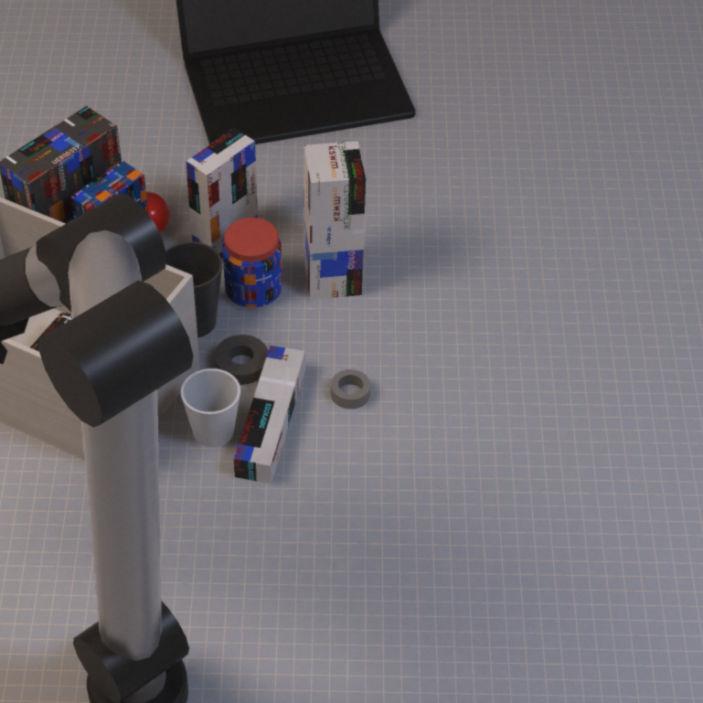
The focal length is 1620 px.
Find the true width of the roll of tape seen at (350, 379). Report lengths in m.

0.05 m.

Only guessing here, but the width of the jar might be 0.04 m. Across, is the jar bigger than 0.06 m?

Yes.

